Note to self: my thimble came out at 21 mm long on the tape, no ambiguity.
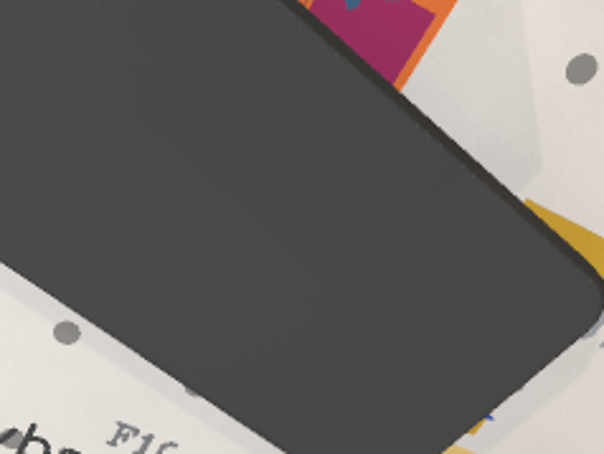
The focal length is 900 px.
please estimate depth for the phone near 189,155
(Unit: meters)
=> about 0.155m
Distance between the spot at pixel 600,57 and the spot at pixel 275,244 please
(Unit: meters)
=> about 0.065m
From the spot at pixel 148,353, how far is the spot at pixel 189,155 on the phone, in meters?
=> about 0.041m
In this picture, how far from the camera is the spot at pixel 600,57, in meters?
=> about 0.168m
